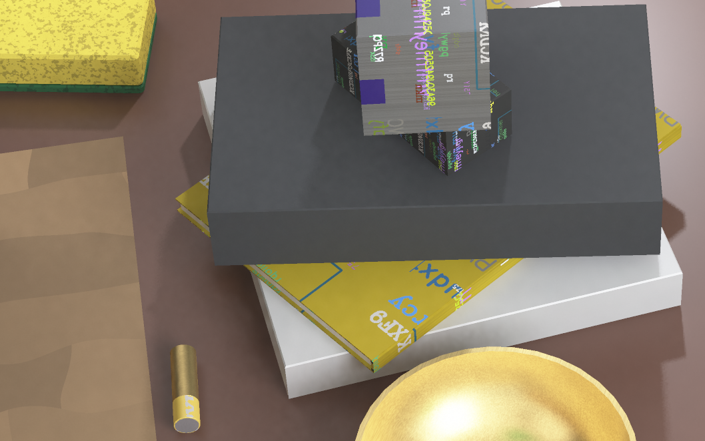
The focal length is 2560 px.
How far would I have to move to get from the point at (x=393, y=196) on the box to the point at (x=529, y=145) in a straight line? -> A string stretched from the point at (x=393, y=196) on the box to the point at (x=529, y=145) would measure 0.08 m.
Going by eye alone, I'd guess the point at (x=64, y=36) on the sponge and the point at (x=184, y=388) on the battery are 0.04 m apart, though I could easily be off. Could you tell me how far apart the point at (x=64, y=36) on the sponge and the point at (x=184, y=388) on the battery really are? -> Measured point to point, the point at (x=64, y=36) on the sponge and the point at (x=184, y=388) on the battery are 0.27 m apart.
